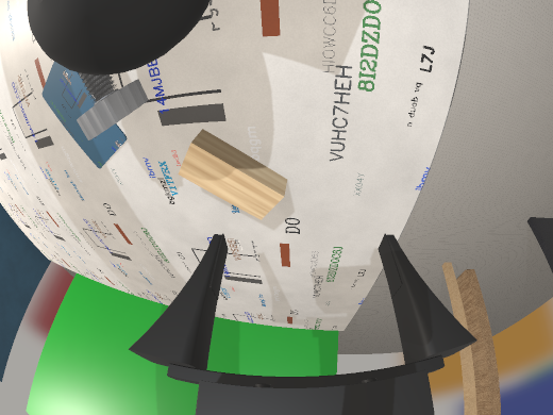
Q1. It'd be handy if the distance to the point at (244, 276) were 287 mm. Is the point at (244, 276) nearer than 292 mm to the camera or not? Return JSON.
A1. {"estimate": true}

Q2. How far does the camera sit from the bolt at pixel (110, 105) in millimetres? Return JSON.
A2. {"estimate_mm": 79}

